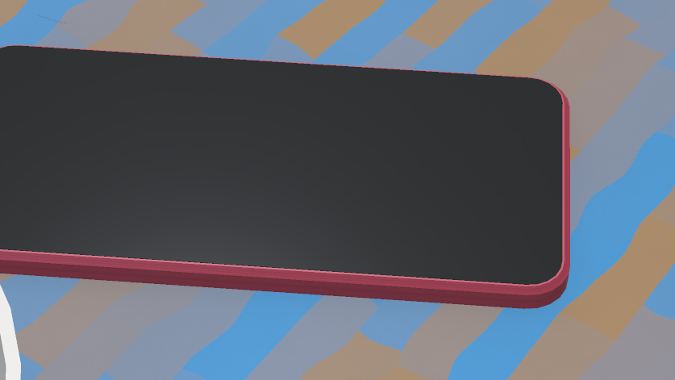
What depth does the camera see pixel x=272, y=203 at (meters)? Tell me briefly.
Somewhere near 0.534 meters.

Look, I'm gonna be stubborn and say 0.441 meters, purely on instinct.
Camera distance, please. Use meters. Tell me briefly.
The camera is 0.534 meters from pixel x=272, y=203.

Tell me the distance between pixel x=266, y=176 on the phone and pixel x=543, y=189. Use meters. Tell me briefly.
Around 0.069 meters.

